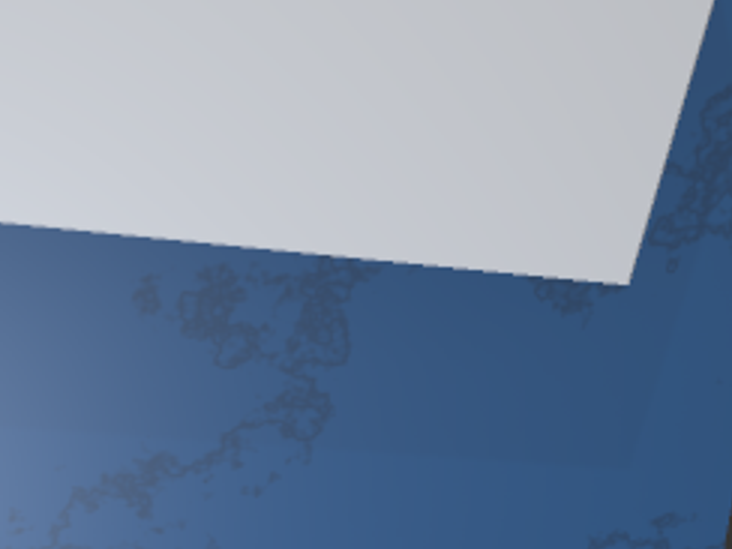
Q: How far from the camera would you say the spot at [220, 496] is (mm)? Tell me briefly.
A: The spot at [220, 496] sits about 321 millimetres away.
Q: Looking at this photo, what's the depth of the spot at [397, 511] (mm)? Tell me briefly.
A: 334 millimetres, roughly.
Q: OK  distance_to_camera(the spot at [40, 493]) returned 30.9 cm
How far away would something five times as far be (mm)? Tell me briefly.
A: That would be 1545 millimetres.
